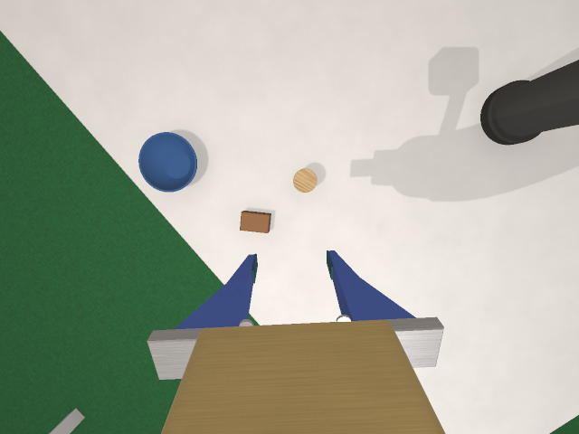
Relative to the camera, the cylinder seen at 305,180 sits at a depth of 393 millimetres.
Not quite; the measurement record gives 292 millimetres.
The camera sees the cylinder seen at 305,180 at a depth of 292 millimetres.
